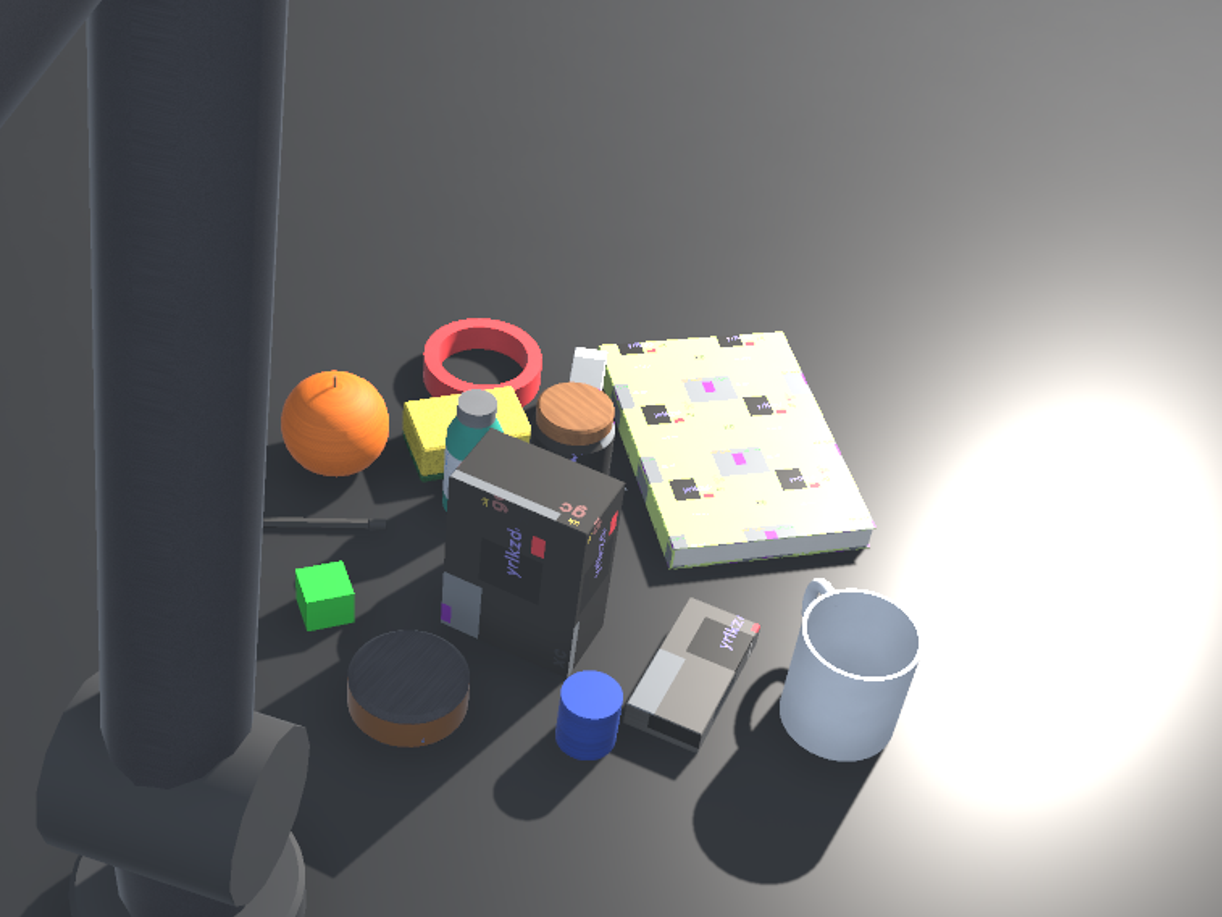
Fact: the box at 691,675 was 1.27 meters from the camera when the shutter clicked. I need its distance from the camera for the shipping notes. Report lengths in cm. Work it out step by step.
Depth = 127.0 cm (your figure)
No estimate is needed, so the answer is 127.0 cm.
